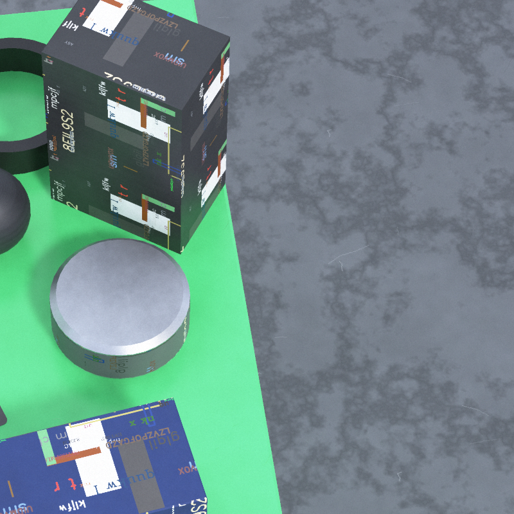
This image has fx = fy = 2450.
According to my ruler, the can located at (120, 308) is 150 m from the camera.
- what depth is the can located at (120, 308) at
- That 150 m doesn't fit this picture. I'd estimate 147 cm.
